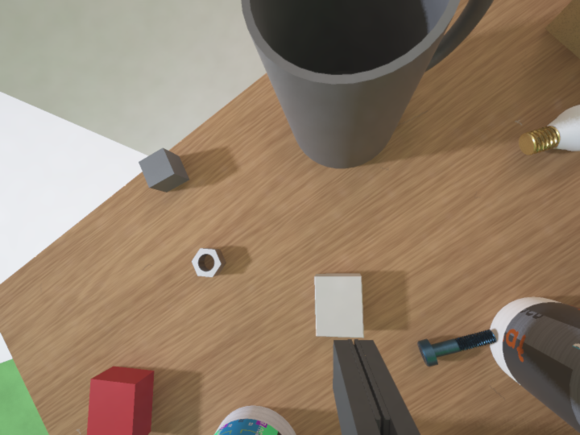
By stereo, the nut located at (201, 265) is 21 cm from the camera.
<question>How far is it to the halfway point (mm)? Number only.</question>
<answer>105</answer>
